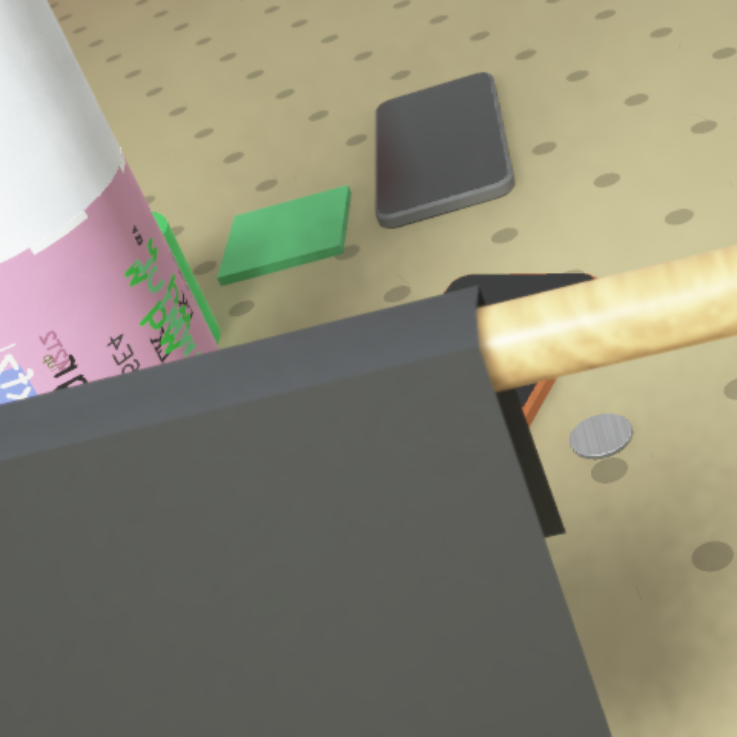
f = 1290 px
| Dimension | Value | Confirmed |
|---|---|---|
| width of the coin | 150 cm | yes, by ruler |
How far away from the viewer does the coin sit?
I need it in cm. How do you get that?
150 cm can't be right, so I'll go by the picture.
True size ≈ 2.2 cm
Endpoints: (570, 436), (631, 436)
Size in pixels = 631 - 570 = 61 px
Distance = focal length * true size / size in pixels = 1290 * 2.2 / 61 = 46.5 cm
